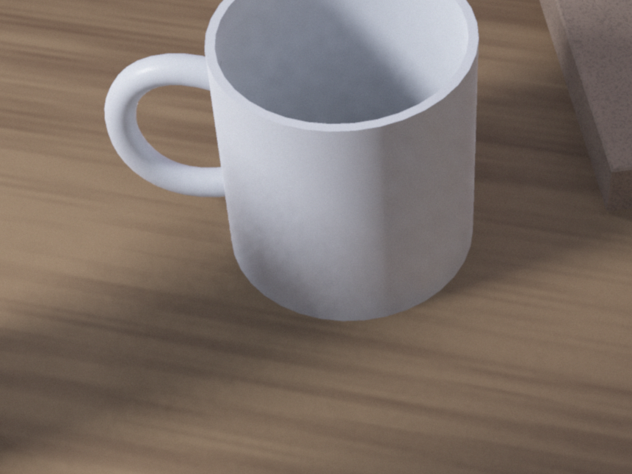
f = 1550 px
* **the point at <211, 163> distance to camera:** 0.554 metres
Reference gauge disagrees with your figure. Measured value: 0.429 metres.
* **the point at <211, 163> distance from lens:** 0.429 metres
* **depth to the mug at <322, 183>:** 0.353 metres
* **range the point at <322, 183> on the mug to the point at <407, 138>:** 0.022 metres
